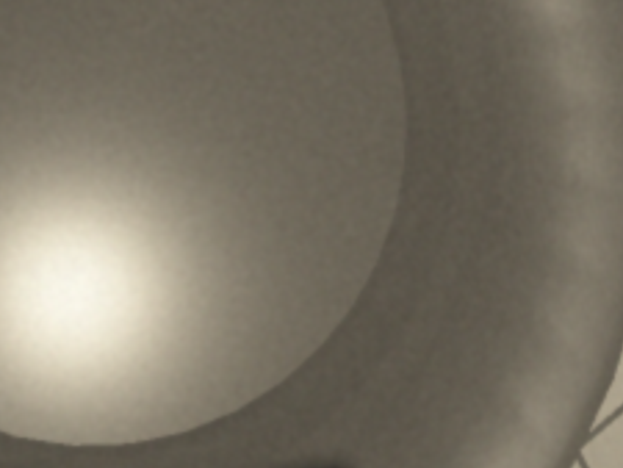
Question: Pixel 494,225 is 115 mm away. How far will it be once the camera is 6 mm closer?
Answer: 109 mm

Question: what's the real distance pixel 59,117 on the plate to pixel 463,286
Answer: ~48 mm

